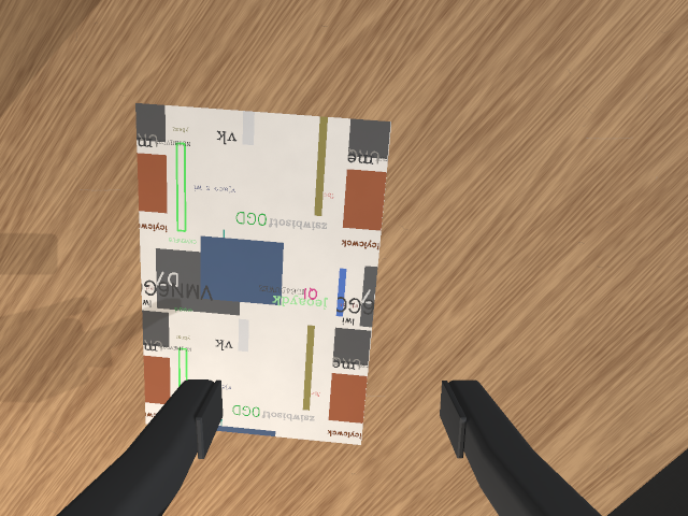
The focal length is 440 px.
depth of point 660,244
36.4 cm
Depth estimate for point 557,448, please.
41.1 cm
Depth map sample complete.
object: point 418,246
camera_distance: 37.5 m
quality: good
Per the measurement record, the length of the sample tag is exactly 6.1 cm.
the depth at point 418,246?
It looks closer to 37.5 cm, so I'd double-check that 37.5 m.
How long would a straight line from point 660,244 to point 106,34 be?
48.1 cm
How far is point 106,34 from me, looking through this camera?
35 cm
